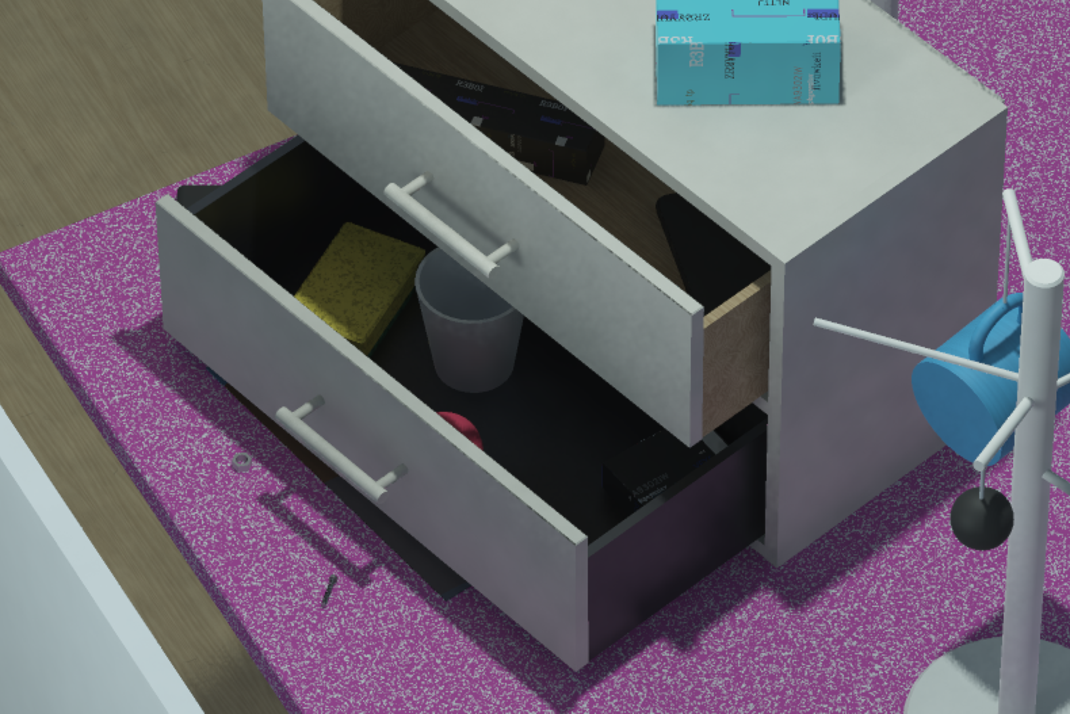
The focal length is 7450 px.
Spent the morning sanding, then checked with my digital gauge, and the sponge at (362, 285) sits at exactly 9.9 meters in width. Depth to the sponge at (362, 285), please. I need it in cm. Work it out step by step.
9.9 meters can't be right, so I'll go by the picture.
True size: about 7.4 cm
Edges: (323, 254), (402, 307)
Apparent size = sqrt((402 - 323)^2 + (307 - 254)^2) = 95 px
Depth = focal length * true size / apparent size = 7450 * 7.4 / 95 = 580.3 cm
